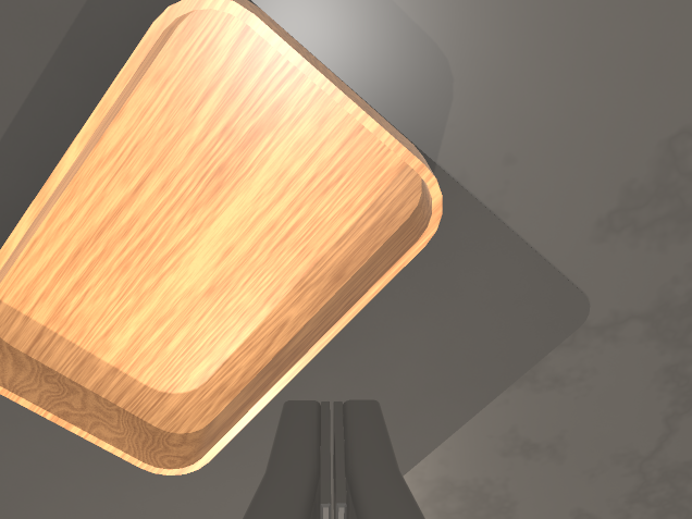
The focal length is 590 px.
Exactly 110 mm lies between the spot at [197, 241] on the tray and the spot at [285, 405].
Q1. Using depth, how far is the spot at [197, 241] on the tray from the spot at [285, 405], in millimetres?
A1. 110

